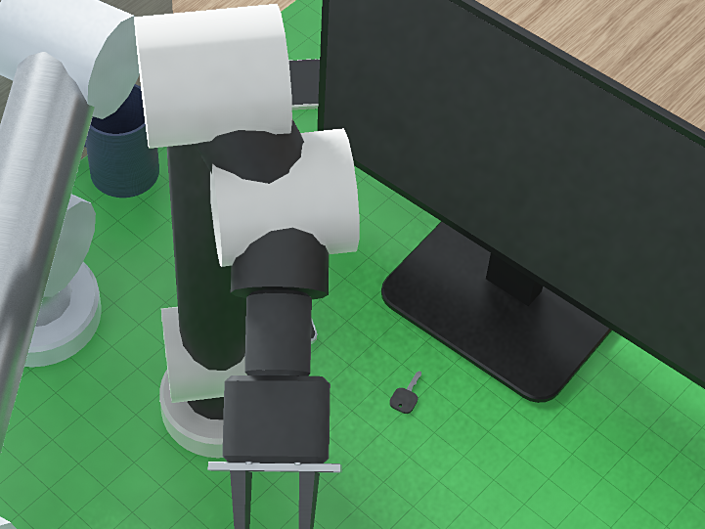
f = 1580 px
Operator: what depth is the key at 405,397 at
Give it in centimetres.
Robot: 159
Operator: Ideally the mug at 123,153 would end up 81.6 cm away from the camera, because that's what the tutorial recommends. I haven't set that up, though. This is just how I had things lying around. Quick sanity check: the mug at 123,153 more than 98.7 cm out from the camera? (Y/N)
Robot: Y
